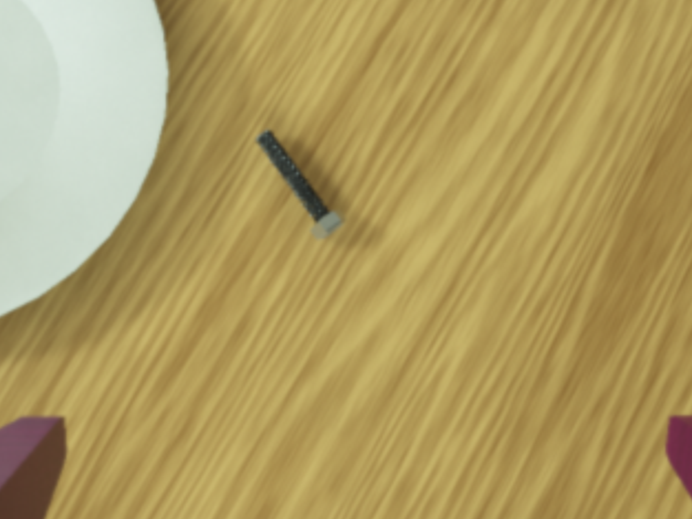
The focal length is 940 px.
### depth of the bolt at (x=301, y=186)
Around 27.1 cm

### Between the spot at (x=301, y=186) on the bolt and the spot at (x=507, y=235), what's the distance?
Around 6.3 cm

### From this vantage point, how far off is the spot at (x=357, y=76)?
Around 28.6 cm

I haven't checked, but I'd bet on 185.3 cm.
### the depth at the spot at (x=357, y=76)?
Around 28.6 cm

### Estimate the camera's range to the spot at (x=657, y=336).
Around 28.2 cm

